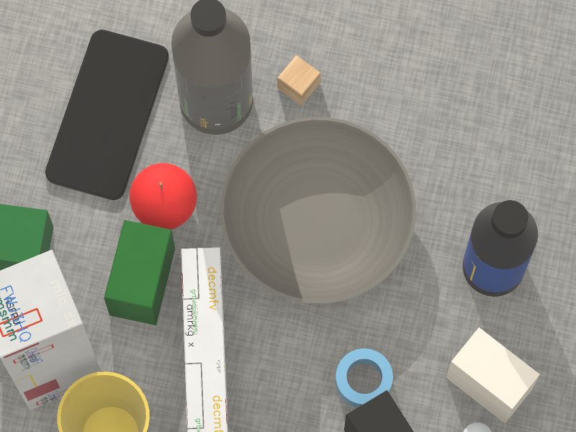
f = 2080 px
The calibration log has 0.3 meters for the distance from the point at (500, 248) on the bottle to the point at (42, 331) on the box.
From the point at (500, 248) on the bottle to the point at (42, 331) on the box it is 0.3 meters.
